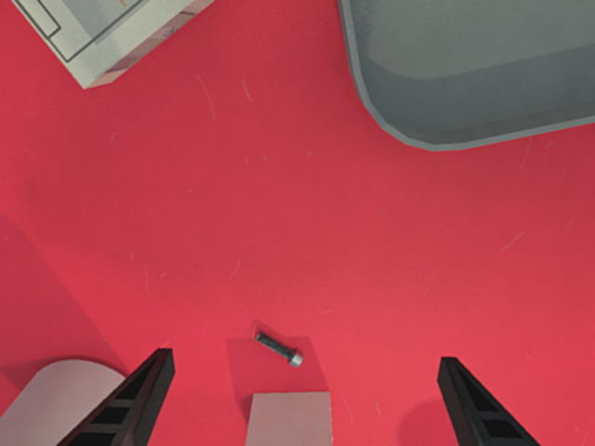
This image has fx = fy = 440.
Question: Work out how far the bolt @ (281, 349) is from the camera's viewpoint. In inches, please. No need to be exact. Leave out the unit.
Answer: 10

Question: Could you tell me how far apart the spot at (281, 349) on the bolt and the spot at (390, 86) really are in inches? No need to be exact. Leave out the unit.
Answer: 6

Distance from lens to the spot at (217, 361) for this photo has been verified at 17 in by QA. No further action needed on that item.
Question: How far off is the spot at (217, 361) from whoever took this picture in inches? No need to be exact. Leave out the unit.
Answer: 17

